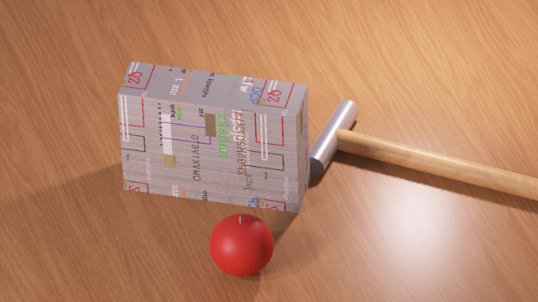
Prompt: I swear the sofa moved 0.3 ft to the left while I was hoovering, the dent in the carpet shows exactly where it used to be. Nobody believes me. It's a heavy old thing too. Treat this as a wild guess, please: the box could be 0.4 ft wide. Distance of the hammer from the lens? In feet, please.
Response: Roughly 15.9 ft.

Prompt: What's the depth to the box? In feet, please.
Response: It's about 15.6 ft away.

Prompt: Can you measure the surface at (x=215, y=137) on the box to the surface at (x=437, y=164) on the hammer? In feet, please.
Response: Straight line: 0.9 ft.

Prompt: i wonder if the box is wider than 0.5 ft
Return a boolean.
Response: True

